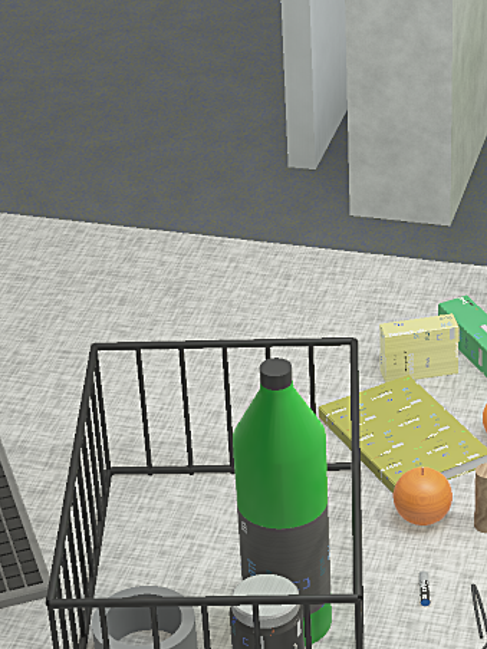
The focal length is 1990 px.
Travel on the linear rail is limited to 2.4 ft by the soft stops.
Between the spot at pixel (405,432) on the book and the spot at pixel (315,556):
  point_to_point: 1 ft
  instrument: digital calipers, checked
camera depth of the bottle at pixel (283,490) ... 5 ft
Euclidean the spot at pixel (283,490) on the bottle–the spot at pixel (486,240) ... 6 ft
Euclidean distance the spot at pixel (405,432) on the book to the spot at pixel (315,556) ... 1 ft
